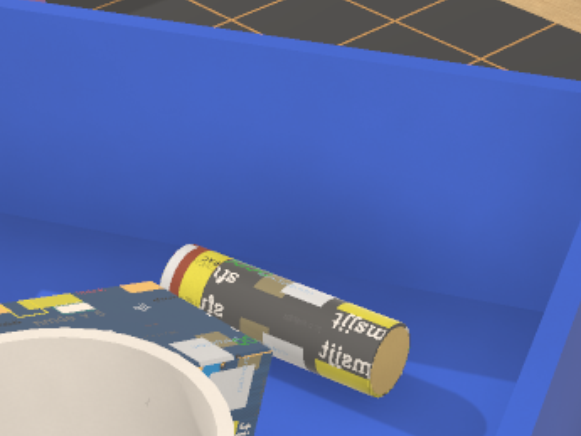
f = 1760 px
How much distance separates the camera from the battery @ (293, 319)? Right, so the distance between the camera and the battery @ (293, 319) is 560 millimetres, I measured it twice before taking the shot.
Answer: 560 millimetres
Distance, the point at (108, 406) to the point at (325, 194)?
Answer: approximately 210 millimetres
